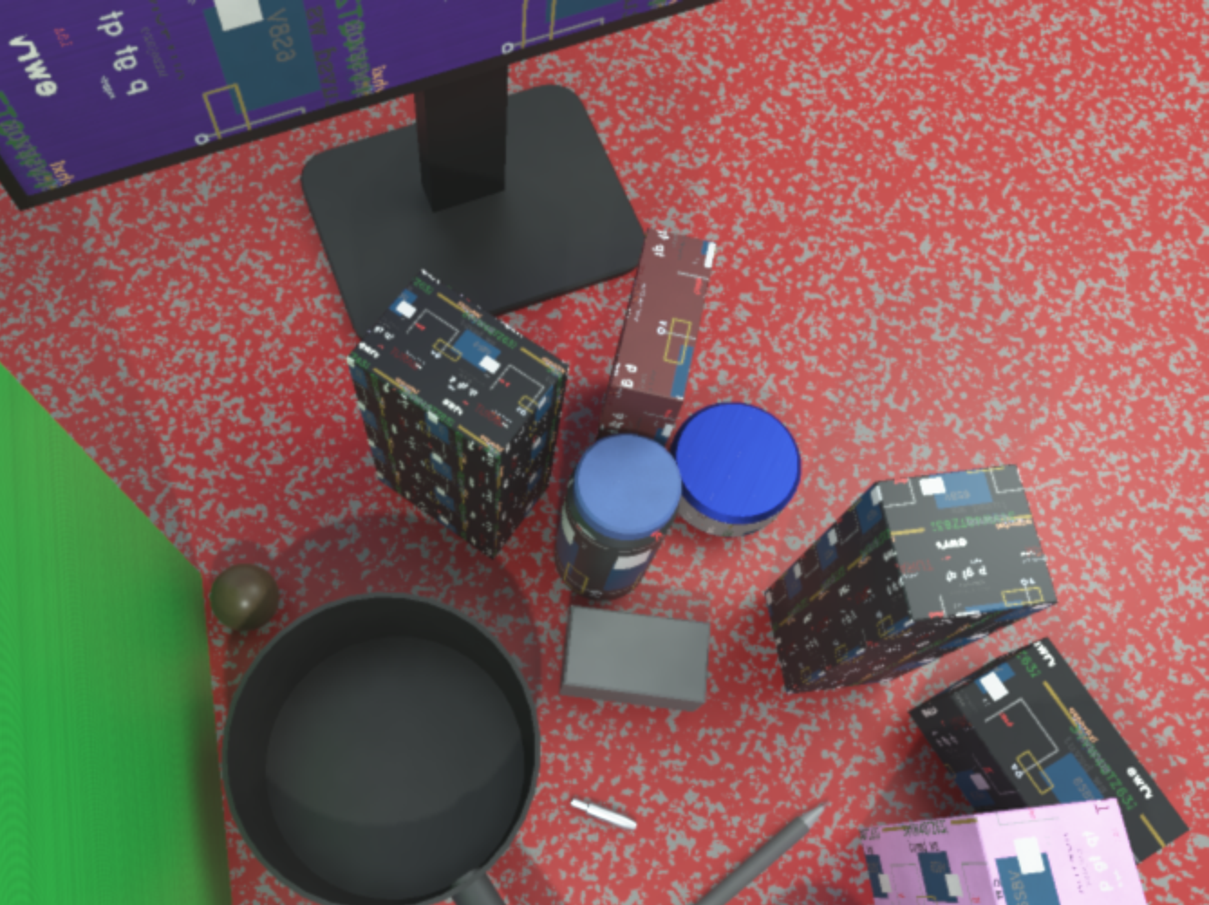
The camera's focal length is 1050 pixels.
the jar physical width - 5.7 centimeters
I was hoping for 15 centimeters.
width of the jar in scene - 5.7 centimeters
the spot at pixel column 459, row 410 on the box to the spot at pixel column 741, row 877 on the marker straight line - 32.3 centimeters
